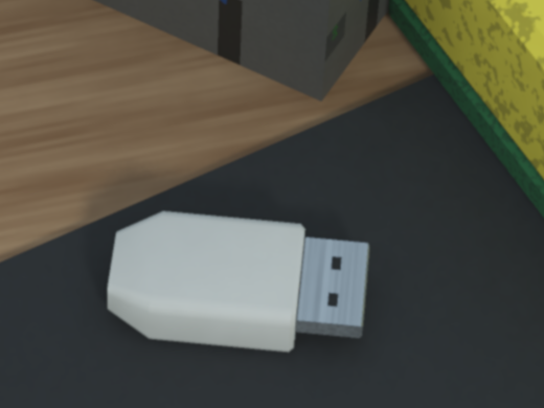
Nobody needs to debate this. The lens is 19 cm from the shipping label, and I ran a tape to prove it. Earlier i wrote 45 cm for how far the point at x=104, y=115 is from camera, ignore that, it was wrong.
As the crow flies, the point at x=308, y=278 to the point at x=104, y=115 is 5 cm.
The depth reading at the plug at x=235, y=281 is 35 cm.
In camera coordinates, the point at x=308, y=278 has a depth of 35 cm.
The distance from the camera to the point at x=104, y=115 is 38 cm.
